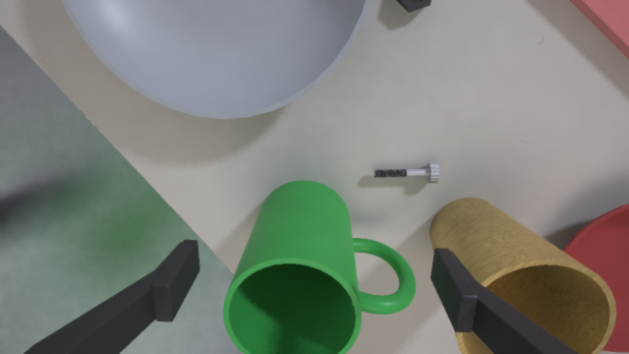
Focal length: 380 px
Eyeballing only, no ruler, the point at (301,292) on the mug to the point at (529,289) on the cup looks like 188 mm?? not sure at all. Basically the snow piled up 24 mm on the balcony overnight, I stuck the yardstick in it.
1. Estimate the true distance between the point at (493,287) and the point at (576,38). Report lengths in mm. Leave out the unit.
169
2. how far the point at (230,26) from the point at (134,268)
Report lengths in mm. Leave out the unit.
1343
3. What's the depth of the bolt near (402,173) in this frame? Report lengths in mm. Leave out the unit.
266
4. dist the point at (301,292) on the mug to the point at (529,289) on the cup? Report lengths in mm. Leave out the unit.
147
